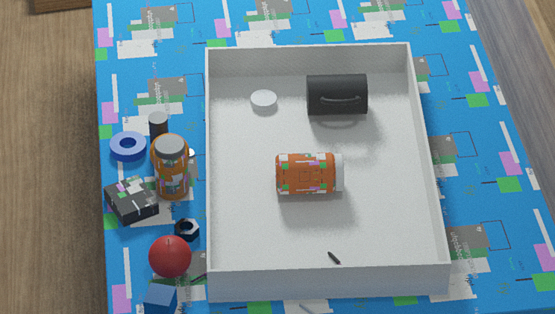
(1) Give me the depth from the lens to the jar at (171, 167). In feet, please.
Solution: 7.9 ft
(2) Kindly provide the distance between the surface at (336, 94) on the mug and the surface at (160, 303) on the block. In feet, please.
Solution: 1.9 ft
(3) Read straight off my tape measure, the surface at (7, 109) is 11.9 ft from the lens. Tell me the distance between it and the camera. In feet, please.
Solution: 11.9 ft
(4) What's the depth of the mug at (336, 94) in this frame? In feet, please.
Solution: 8.5 ft
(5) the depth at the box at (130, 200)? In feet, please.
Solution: 8 ft
